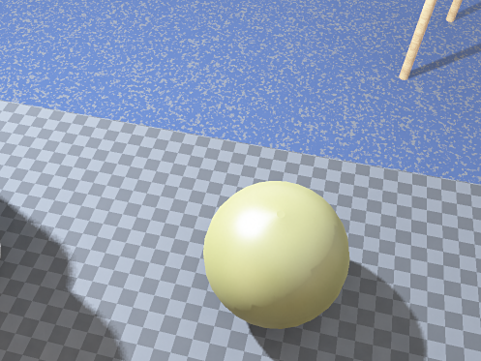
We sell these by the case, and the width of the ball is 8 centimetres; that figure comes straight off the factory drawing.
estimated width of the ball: 8 centimetres
